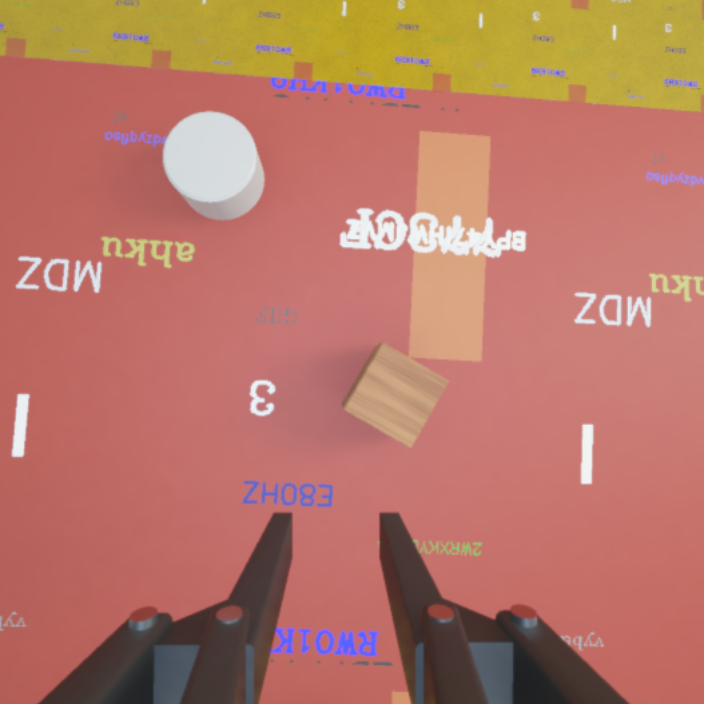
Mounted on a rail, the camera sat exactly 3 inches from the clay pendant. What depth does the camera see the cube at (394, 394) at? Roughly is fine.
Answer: Somewhere near 8 inches.
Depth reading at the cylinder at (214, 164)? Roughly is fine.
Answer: About 8 inches from the camera.
